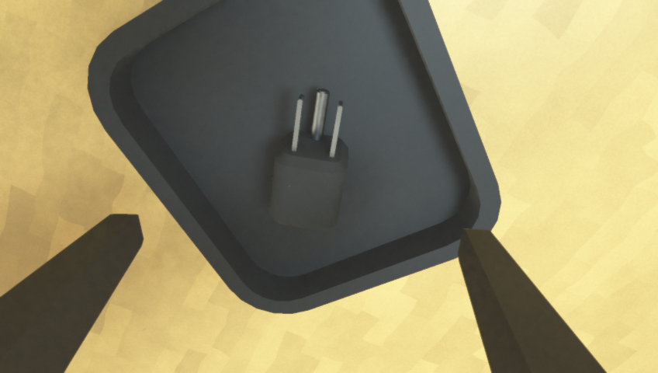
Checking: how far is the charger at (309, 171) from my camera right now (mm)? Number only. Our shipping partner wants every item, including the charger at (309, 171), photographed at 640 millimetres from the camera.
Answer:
142
